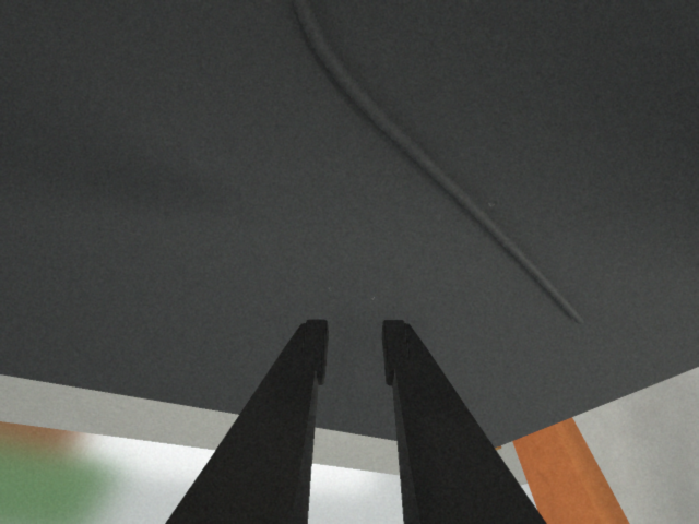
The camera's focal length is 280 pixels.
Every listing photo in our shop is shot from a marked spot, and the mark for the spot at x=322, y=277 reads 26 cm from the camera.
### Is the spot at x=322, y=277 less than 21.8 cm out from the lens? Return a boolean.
False

